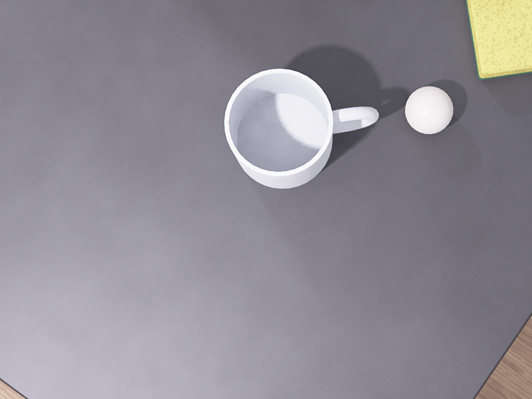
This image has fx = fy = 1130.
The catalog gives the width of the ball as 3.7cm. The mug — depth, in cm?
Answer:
approx. 92.4 cm
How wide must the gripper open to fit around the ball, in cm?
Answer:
3.7 cm
